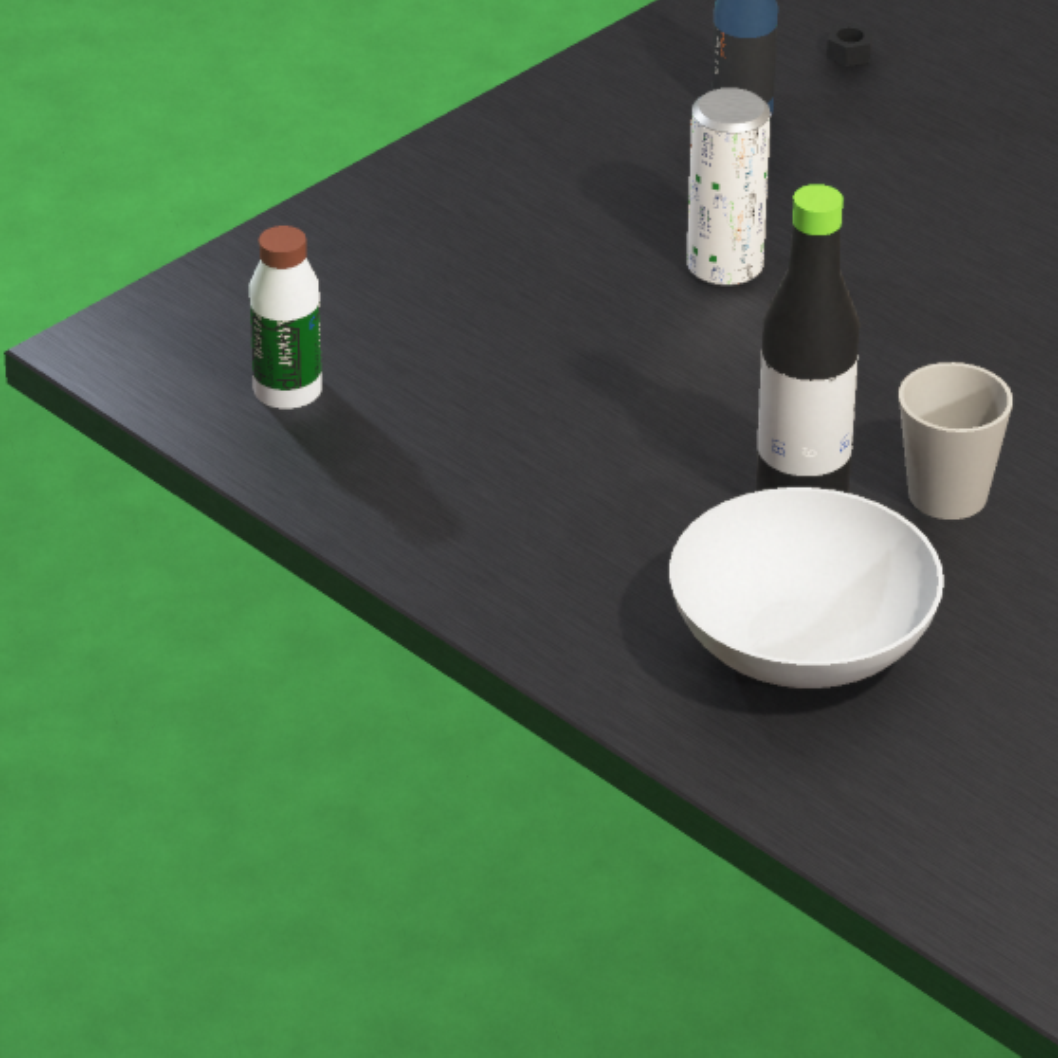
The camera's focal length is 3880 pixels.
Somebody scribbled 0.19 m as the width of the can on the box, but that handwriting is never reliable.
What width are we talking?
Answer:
approximately 0.05 m
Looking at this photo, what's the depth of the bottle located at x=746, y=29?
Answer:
approximately 2.8 m
